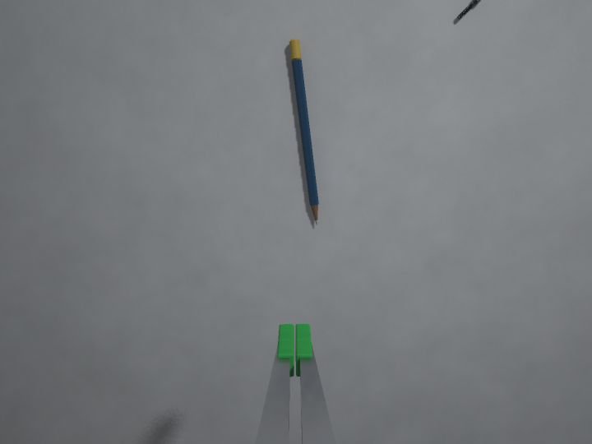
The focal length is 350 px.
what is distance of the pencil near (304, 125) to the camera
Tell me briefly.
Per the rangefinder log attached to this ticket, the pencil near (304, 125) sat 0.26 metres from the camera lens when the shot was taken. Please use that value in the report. 0.26 metres, going by the figure you gave.
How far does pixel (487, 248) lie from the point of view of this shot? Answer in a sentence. That's 0.288 metres.
